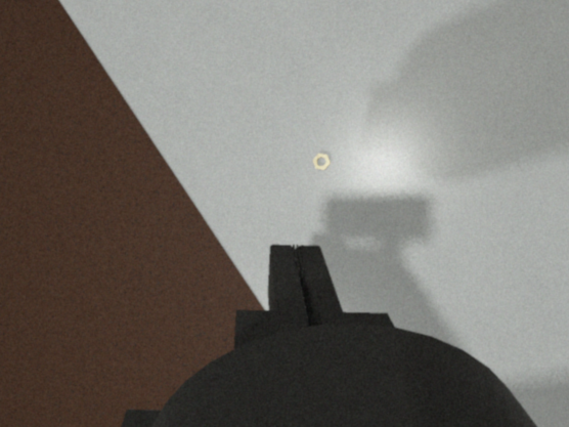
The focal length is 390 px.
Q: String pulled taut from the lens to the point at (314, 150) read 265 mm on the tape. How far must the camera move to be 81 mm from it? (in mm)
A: 184
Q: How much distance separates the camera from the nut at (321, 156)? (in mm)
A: 259
